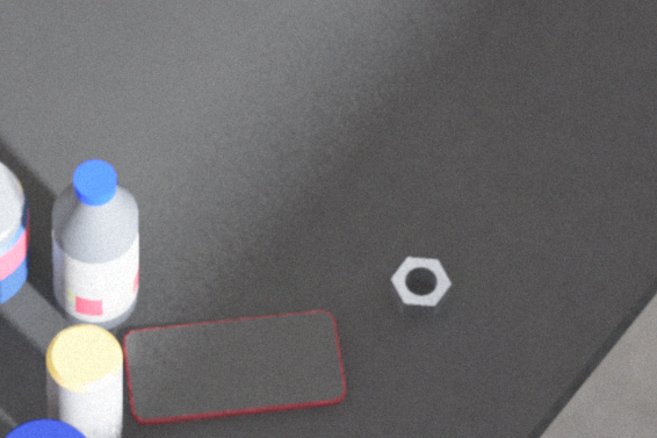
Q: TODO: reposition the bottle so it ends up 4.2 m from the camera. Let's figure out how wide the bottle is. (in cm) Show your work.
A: Distance ≈ 323.2 cm
Edge pixels: (52, 245), (137, 245)
Apparent size = 137 − 52 = 85 px
Focal length ≈ 4510 px
Real size = distance × apparent size / focal length = 323.2 × 85 / 4510 = 6.1 cm
